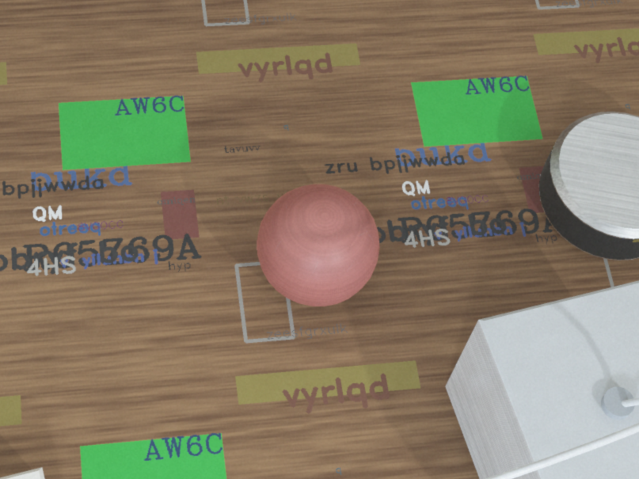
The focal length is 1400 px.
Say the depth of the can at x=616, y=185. 31.5 in.
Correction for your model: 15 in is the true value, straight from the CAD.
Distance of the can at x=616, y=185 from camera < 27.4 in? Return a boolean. True
